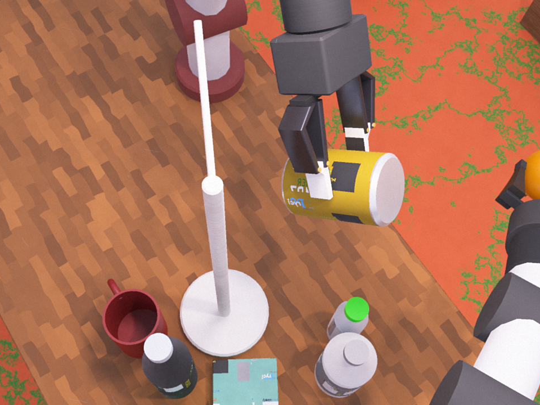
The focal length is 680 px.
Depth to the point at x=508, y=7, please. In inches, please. 82.9
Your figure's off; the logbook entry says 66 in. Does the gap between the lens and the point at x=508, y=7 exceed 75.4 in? No.
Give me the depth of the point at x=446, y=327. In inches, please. 31.2
